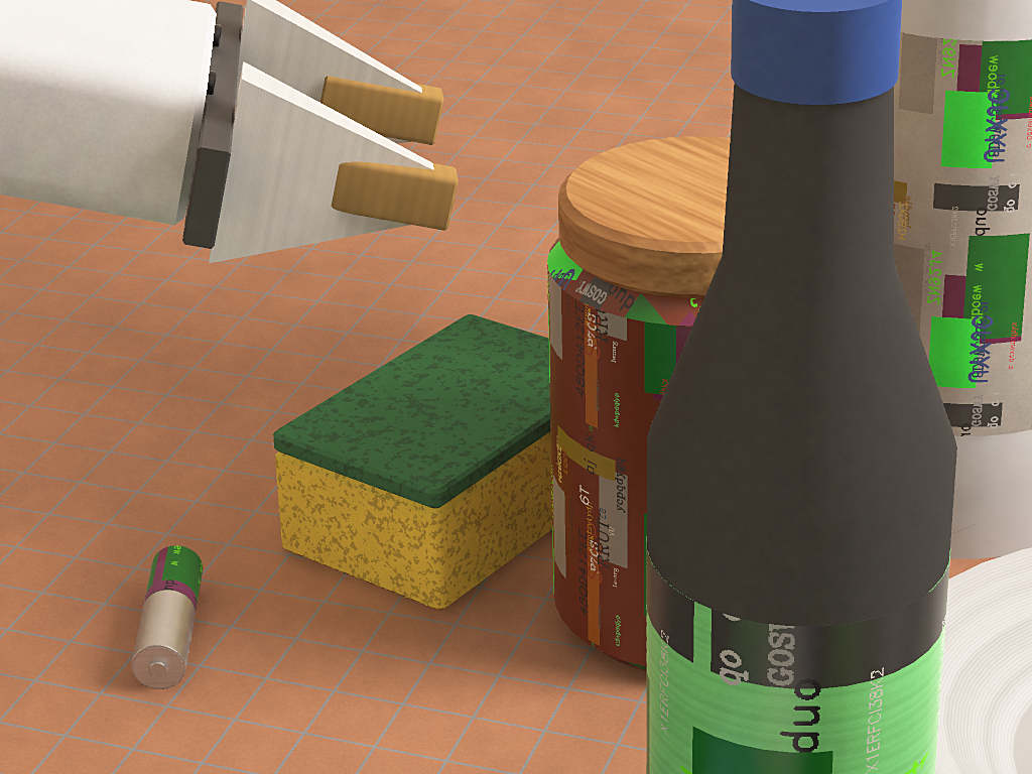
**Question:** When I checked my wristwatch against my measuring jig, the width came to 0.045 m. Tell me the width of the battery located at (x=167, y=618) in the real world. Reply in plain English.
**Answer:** Around 0.014 m, I'd say.

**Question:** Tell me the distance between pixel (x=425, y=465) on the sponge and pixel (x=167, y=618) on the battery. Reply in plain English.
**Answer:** About 0.081 m.

